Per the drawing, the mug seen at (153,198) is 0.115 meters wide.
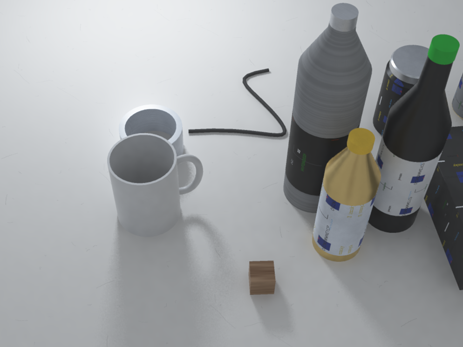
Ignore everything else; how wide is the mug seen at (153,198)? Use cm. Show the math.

True size ≈ 11.5 cm (given)
Answer: 11.5 cm
